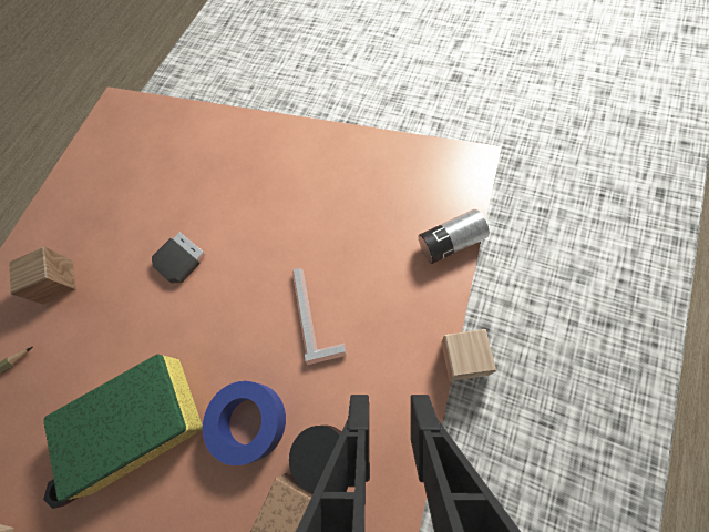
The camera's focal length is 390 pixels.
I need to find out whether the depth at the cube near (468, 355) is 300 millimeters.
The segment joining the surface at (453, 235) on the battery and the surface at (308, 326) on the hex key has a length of 133 millimeters.
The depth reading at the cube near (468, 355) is 260 millimeters.
